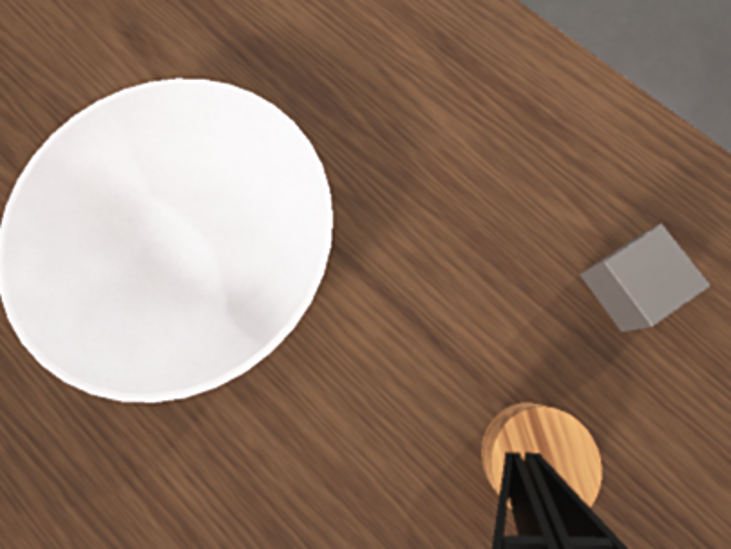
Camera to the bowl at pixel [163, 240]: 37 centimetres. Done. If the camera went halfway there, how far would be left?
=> 18.5 centimetres
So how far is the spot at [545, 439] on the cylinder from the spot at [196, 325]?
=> about 22.7 centimetres
